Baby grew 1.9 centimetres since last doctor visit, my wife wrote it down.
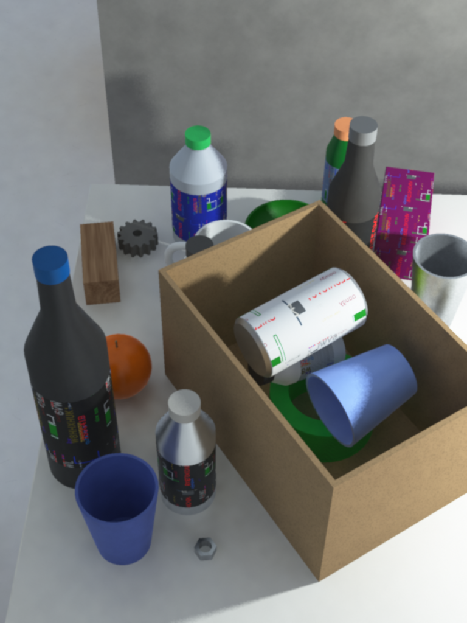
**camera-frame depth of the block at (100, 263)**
121 centimetres.

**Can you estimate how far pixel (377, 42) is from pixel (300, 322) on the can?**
64.6 centimetres.

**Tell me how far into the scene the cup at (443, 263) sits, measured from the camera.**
118.1 centimetres.

